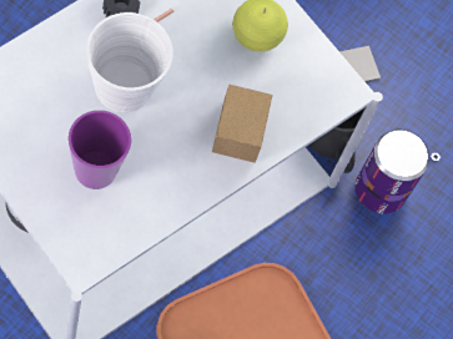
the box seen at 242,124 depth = 1.7 metres
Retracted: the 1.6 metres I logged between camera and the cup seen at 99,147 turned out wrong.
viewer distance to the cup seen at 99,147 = 1.7 metres
